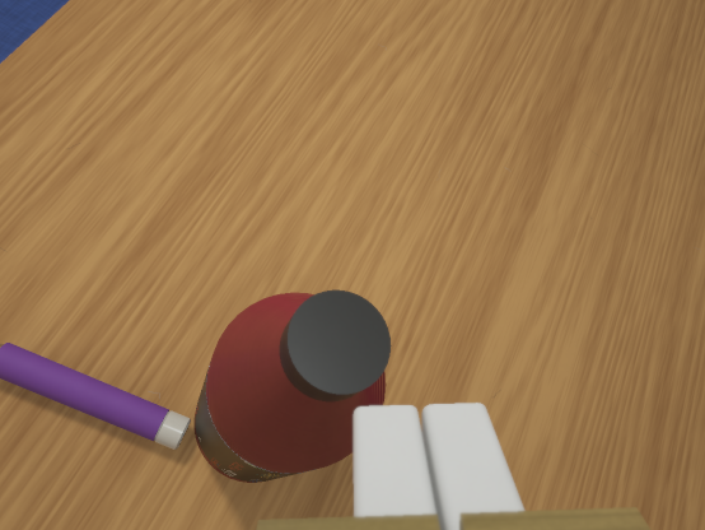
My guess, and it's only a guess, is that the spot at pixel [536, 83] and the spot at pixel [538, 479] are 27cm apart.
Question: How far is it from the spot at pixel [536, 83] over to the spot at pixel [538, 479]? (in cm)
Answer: 30cm.

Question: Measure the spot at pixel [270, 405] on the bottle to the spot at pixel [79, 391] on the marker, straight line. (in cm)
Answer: 15cm.

